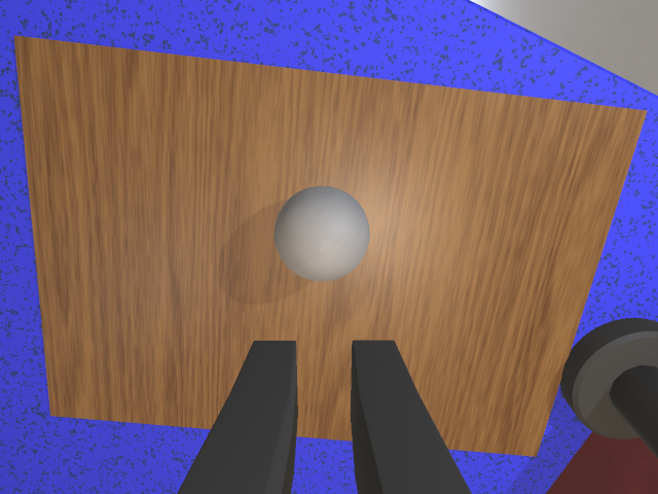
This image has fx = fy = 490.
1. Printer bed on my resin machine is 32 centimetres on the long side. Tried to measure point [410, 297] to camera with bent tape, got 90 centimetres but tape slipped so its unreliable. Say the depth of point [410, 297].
33.9 centimetres
